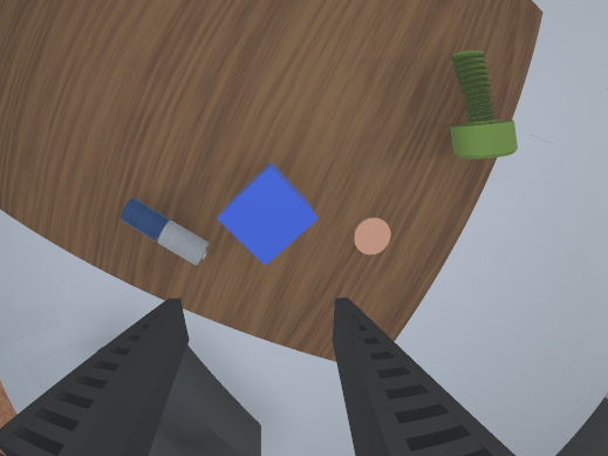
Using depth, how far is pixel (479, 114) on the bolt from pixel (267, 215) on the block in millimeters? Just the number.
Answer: 120
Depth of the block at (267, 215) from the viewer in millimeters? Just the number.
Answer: 118
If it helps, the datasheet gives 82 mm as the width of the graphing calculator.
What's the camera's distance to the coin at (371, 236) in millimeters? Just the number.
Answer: 164
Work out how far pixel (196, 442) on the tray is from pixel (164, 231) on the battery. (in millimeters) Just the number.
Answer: 202
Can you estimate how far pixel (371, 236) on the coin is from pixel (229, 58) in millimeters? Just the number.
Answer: 125
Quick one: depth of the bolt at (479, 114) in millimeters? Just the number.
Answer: 128
